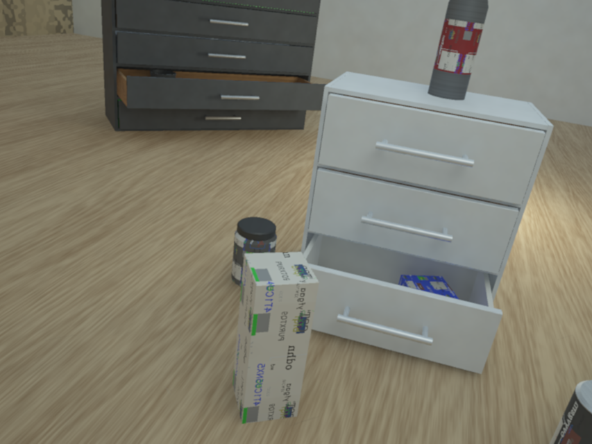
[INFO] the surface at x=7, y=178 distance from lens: 46.9 inches
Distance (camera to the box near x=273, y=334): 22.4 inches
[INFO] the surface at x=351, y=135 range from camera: 30 inches
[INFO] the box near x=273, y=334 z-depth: 22.4 inches
